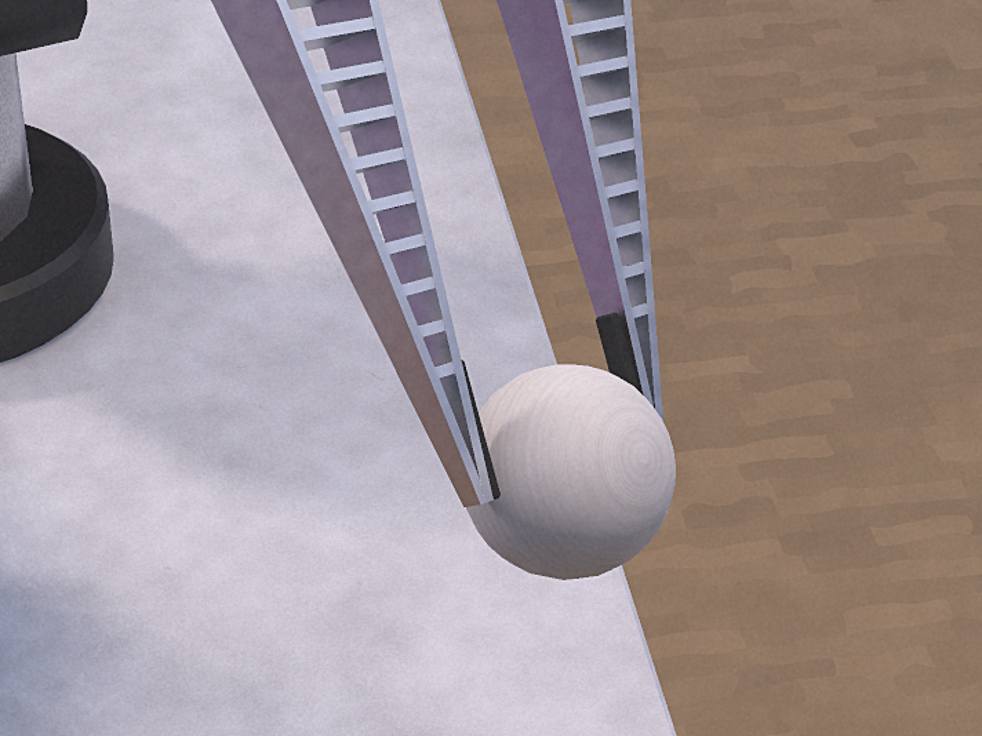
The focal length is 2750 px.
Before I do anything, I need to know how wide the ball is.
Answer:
36 millimetres.
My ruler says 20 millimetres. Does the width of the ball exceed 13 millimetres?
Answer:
Yes.
